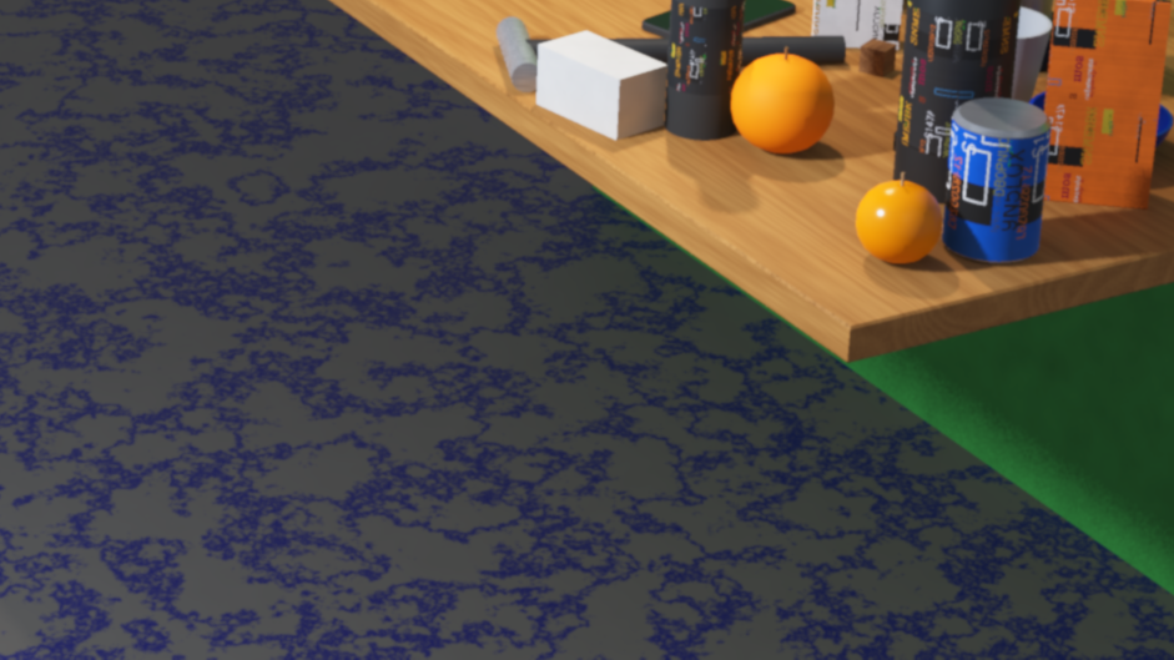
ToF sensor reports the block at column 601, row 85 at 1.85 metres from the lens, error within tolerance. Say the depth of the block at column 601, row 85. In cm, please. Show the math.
Distance = 185.0 cm (your figure)
Answer: 185.0 cm
